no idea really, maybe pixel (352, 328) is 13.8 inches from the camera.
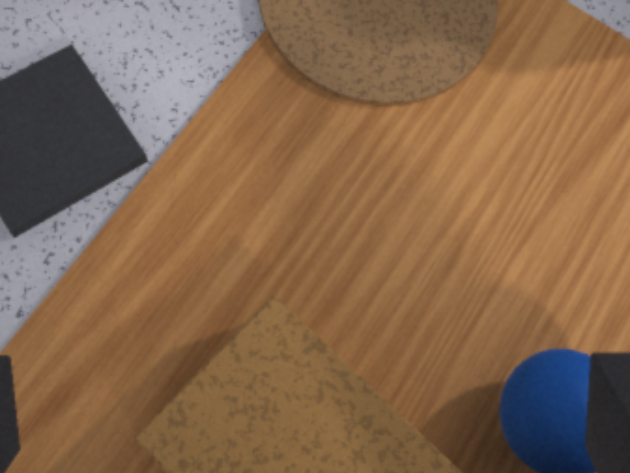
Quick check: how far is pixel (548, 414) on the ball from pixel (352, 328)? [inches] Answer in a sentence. A string stretched from pixel (548, 414) on the ball to pixel (352, 328) would measure 2.9 inches.
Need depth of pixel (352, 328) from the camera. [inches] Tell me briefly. Pixel (352, 328) has a depth from the camera of 12.2 inches.
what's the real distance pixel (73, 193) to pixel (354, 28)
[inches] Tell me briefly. From pixel (73, 193) to pixel (354, 28) it is 4.7 inches.
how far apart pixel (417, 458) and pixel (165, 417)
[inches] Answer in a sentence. The vector from pixel (417, 458) to pixel (165, 417) has a length of 2.9 inches.
